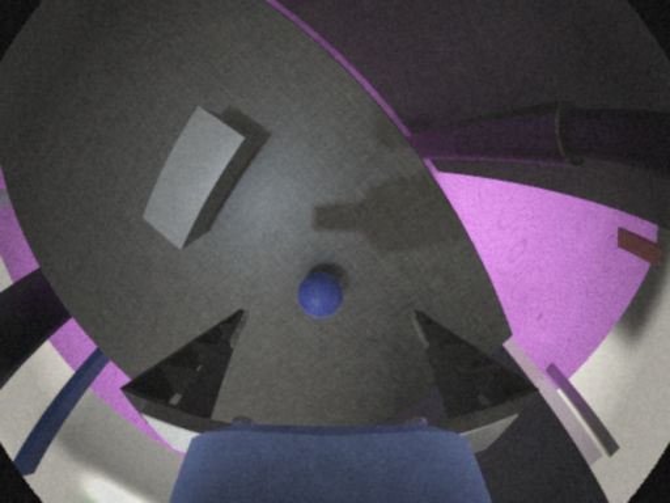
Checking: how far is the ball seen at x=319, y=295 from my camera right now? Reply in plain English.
199mm or so.
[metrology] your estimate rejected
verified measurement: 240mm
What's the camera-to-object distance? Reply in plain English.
240mm from the camera.
